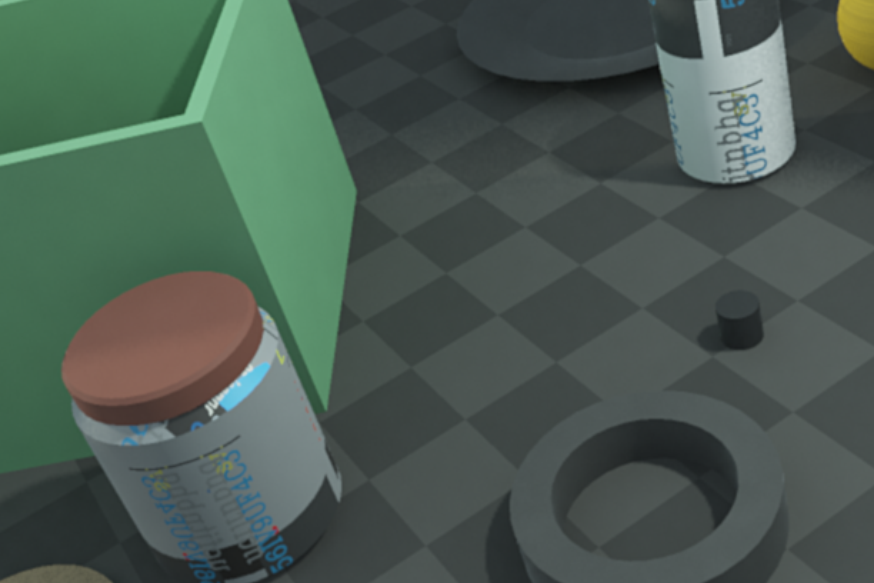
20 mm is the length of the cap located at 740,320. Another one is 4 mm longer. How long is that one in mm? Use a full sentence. It works out to 24 mm.
